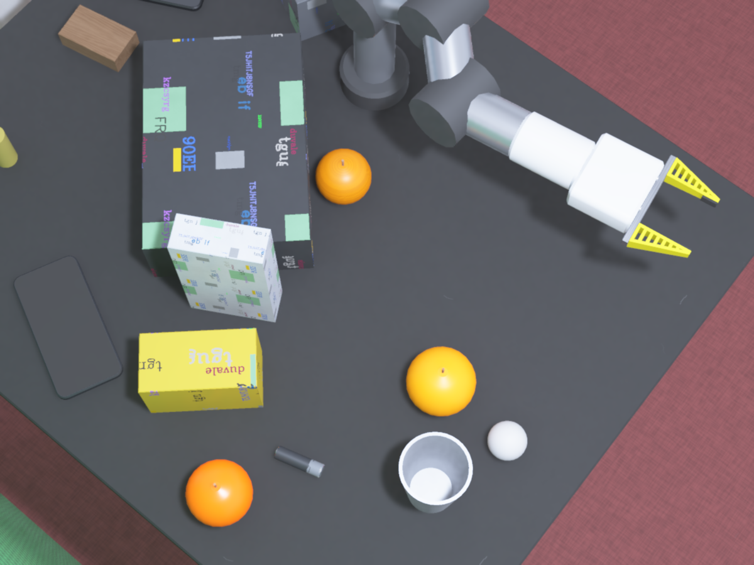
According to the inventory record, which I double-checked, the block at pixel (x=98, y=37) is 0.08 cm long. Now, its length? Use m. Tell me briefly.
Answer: That 0.08 cm doesn't fit this picture. I'd estimate 0.08 m.
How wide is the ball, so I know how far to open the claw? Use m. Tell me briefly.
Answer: My estimate is 0.04 m.
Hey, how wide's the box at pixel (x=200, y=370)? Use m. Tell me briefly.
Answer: Probably around 0.12 m.
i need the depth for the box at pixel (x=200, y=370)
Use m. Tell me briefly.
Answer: About 1.2 m from the camera.
